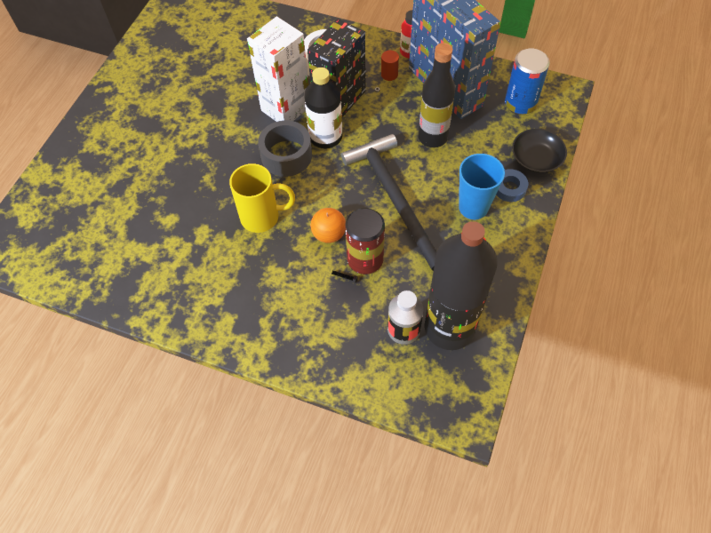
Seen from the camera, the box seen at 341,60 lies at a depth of 1.31 metres.
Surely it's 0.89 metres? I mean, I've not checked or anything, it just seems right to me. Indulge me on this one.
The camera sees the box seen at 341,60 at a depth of 1.31 metres.
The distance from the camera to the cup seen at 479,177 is 1.29 metres.
